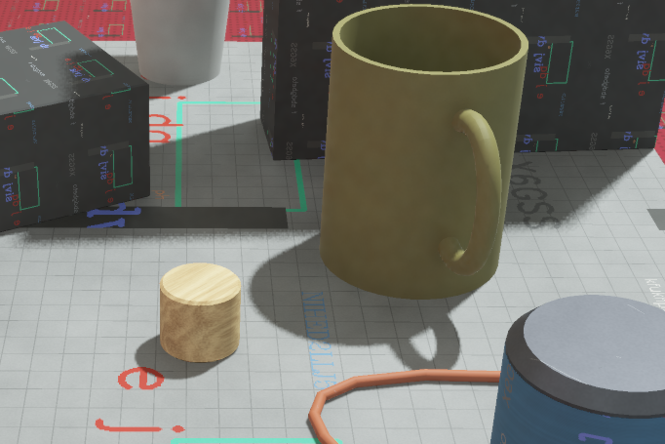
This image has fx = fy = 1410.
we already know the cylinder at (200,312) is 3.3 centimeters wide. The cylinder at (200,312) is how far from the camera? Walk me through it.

Physical span ≈ 3.3 cm (your figure)
Opposite edges: (160, 312), (240, 312)
Span in pixels = 240 - 160 = 80 px
Depth = focal length · physical span / span in pixels = 1410 · 3.3 / 80 = 58.2 cm
